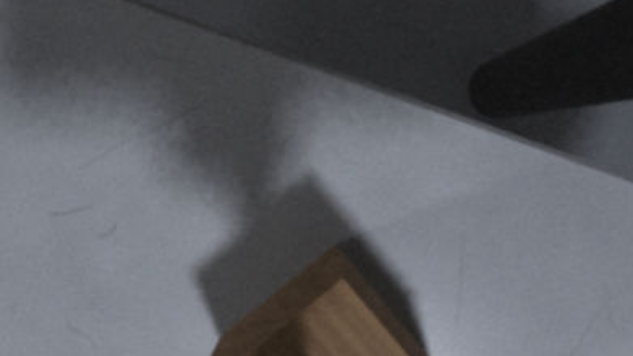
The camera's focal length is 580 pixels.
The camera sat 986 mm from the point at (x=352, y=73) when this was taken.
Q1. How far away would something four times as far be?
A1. Going by the figure you gave, it's 3944 mm.

